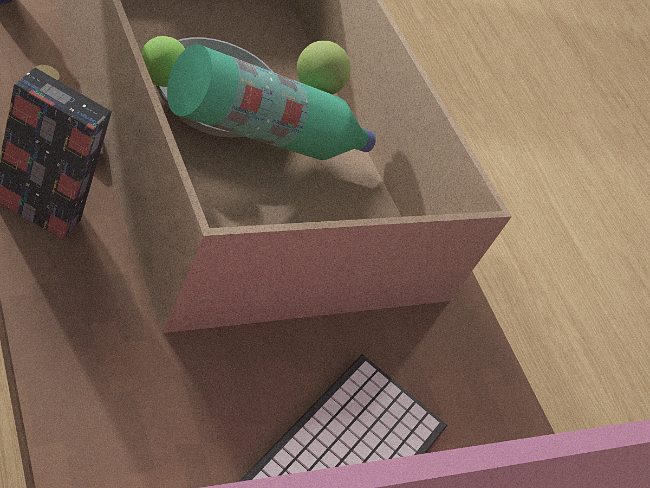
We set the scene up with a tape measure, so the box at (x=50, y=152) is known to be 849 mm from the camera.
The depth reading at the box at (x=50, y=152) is 849 mm.
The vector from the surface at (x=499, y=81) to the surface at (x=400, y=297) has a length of 1444 mm.
